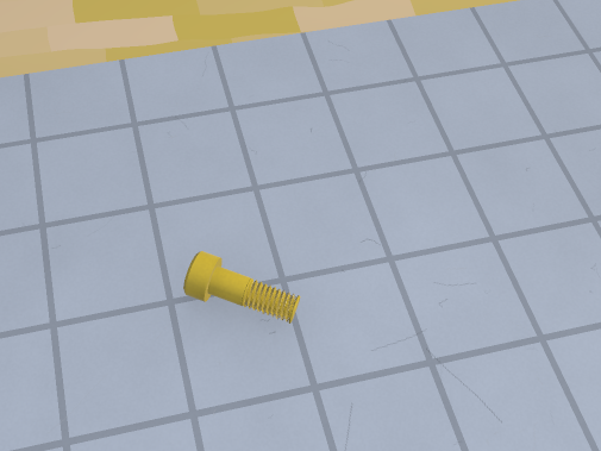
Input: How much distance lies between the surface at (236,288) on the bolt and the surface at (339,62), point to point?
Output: 9.6 centimetres
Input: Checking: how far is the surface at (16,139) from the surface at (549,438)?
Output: 17 centimetres
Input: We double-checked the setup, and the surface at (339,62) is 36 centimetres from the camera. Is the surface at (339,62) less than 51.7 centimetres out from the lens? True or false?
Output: True
